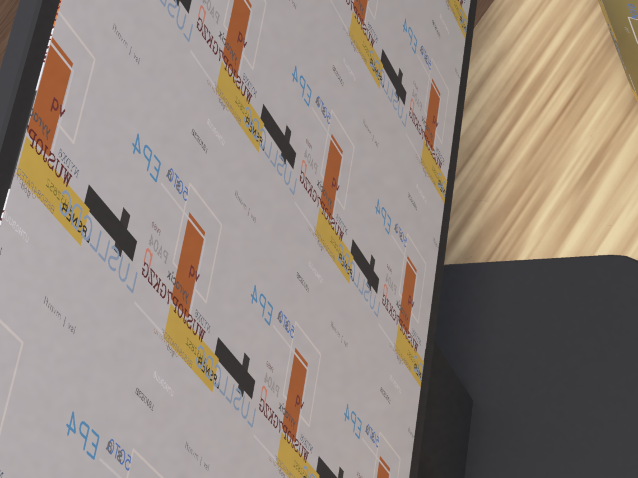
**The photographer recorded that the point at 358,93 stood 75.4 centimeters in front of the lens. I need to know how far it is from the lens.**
75.4 centimeters

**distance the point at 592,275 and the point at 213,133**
Approximately 35.4 centimeters

